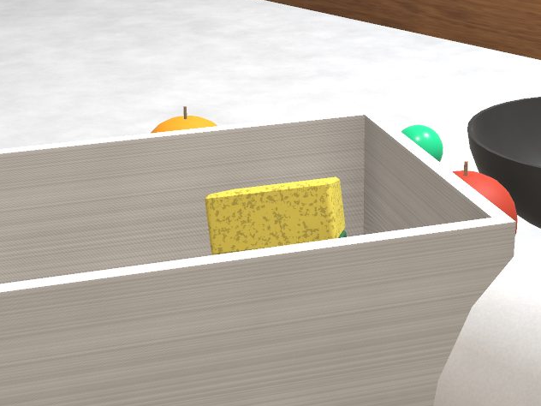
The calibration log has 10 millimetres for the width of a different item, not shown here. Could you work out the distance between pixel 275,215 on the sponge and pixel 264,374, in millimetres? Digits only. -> 84
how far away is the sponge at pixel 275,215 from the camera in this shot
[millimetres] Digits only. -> 570
